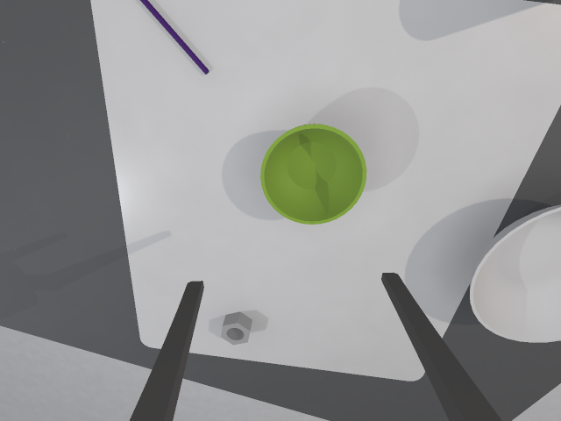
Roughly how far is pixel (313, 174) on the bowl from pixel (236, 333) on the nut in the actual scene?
8.5 in
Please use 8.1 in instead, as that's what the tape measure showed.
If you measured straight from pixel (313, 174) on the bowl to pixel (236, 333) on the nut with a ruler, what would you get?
8.1 in
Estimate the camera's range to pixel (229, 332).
12.9 in
